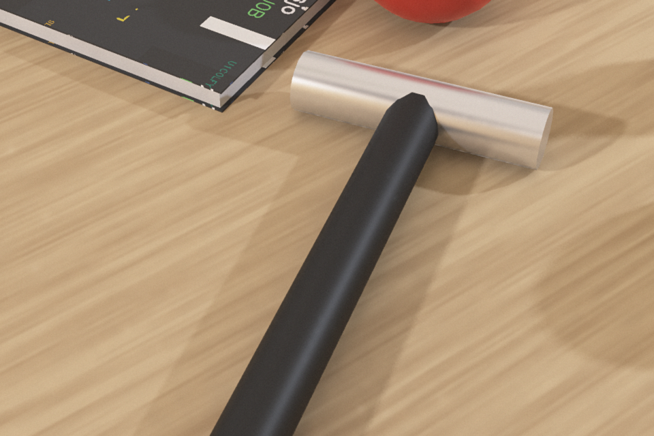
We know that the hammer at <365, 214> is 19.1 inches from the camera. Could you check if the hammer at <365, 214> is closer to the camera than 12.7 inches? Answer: No
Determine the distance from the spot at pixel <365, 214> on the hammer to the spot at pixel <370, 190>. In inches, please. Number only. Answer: 0.5
